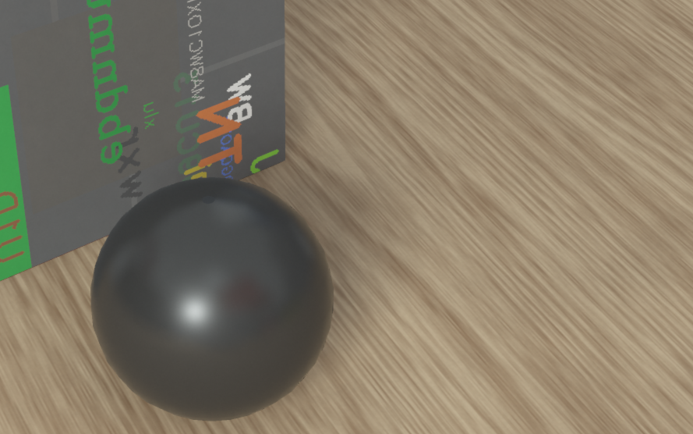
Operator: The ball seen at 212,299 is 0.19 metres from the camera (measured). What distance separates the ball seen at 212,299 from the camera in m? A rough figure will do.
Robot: Using the given value, 0.19 metres.
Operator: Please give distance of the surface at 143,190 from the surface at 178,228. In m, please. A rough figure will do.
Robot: I get 0.05 metres.
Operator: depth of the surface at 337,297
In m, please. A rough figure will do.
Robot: The camera is 0.23 metres from the surface at 337,297.
